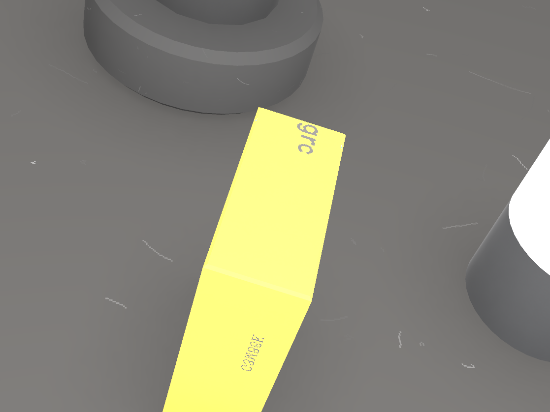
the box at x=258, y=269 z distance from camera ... 19.2 centimetres
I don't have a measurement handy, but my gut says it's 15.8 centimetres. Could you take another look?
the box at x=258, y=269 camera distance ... 19.2 centimetres
